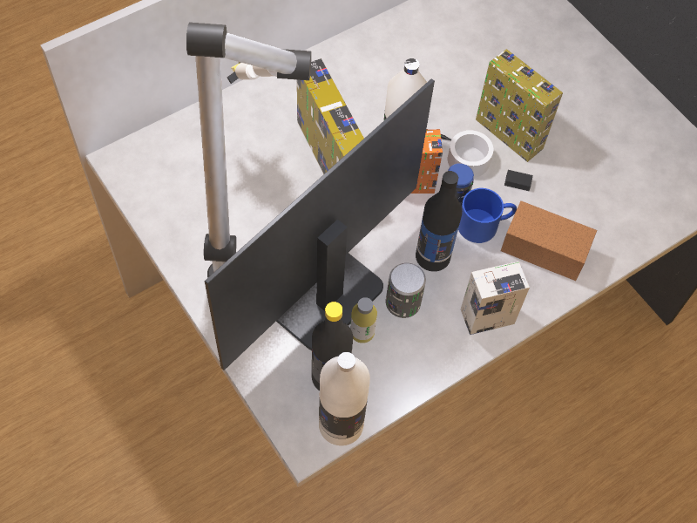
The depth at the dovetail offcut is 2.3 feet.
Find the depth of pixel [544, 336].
9.3 feet

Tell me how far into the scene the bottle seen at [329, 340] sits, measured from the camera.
5.9 feet

